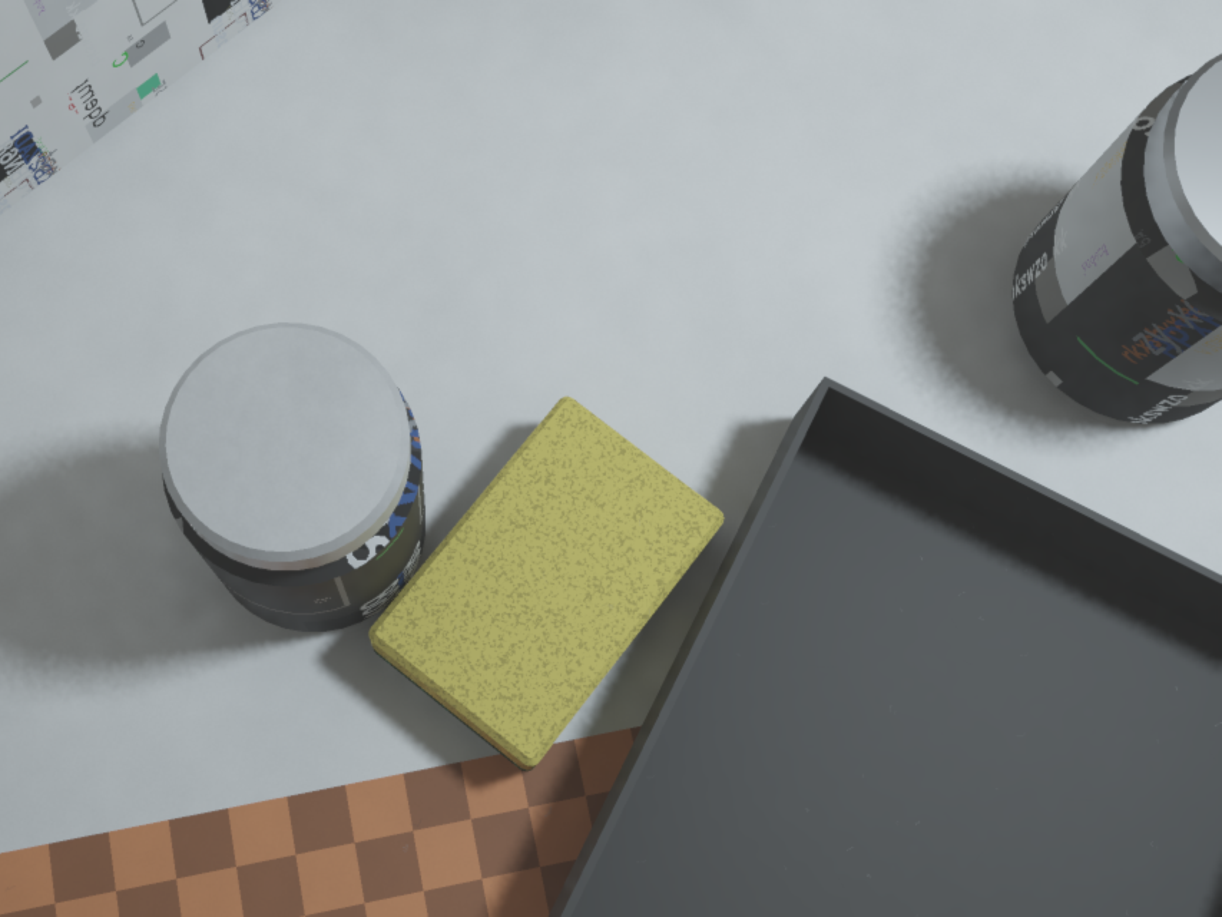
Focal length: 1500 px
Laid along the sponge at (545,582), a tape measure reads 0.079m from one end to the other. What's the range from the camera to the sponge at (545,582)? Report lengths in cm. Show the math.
True size = 7.9 cm (from the question)
Edge pixels: (444, 708), (647, 454)
Apparent size = √((647 - 444)² + (708 - 454)²) = 325 px
Distance from the camera = focal length · true size / apparent size = 1500 · 7.9 / 325 = 36.5 cm
